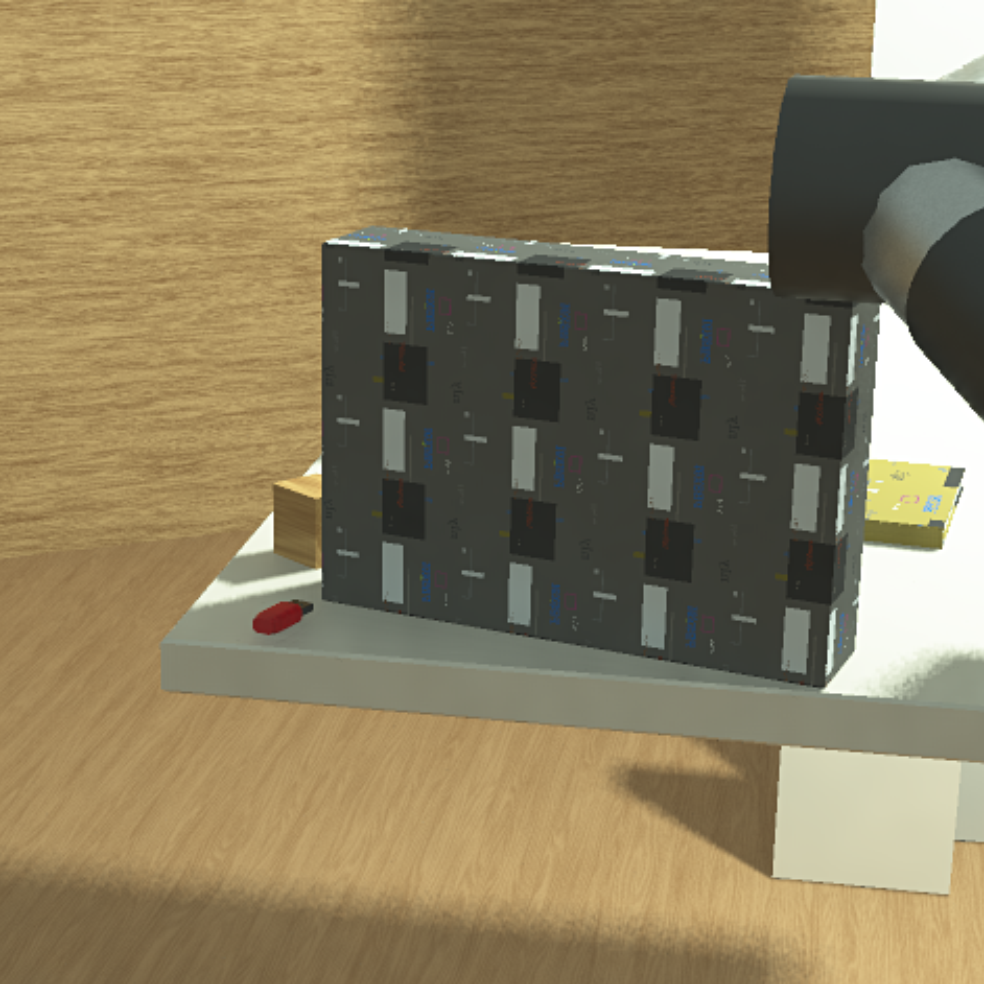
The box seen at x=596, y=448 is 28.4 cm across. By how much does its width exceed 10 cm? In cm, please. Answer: 18.4
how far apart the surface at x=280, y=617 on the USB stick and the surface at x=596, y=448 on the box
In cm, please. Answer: 18.8
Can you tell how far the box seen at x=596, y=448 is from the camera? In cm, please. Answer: 110.8
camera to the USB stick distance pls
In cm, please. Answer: 115.4
